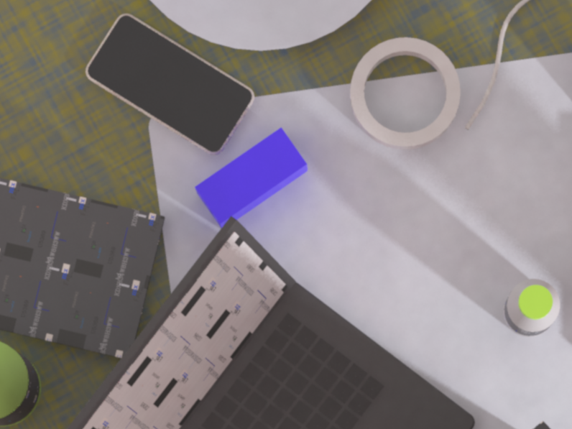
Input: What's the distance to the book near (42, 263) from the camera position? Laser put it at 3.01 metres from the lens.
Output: 3.01 metres
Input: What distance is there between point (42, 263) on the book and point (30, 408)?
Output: around 0.13 metres
